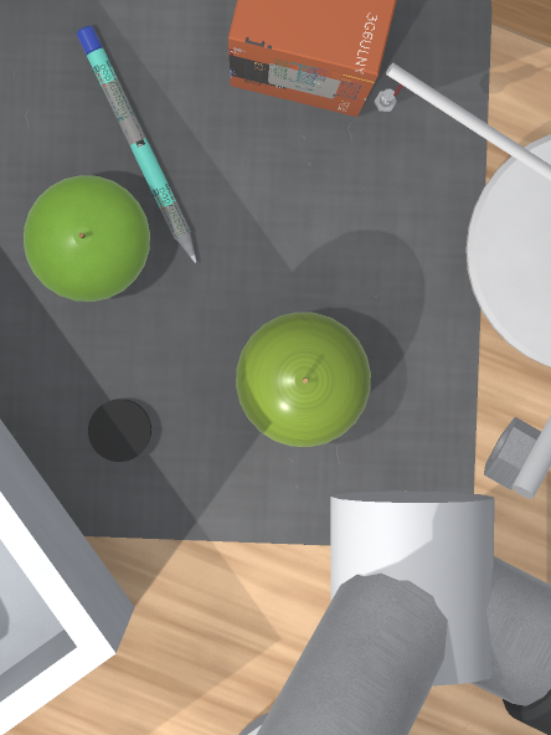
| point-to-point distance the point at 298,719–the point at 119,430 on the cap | 12.6 inches. |
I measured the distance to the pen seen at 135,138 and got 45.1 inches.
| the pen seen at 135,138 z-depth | 45.1 inches. |
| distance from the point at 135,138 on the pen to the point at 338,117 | 4.3 inches. |
